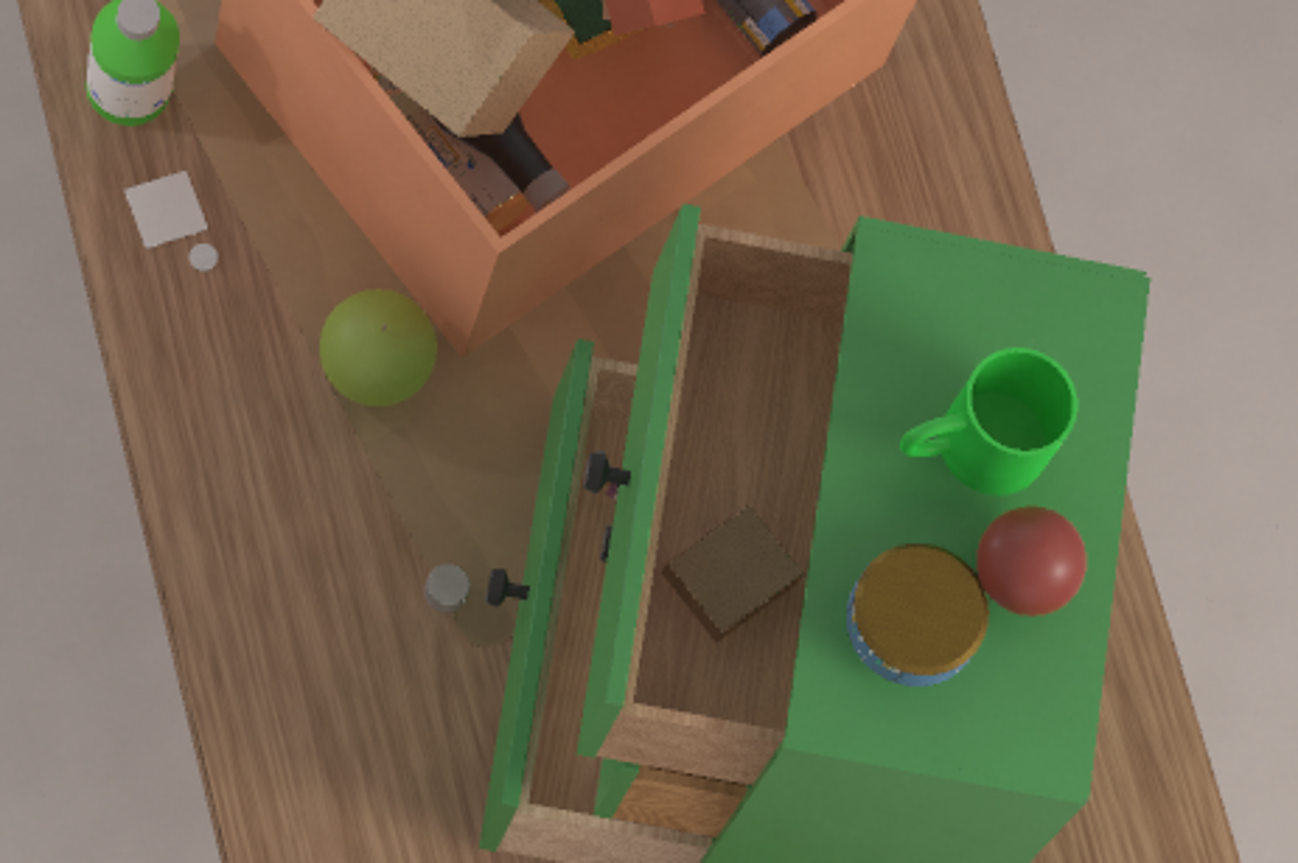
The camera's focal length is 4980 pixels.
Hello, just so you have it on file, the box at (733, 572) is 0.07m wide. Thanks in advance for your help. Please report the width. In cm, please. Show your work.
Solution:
True size = 7.0 cm (from the question)
There's nothing to calculate: the width is 7.0 cm.
